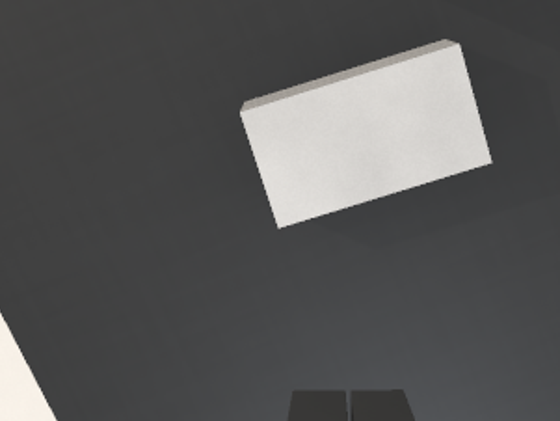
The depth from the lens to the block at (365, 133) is 0.22 m.
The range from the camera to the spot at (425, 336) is 0.262 m.
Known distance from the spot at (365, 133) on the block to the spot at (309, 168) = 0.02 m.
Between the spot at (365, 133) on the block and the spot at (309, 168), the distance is 0.02 m.
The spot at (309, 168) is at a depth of 0.226 m.
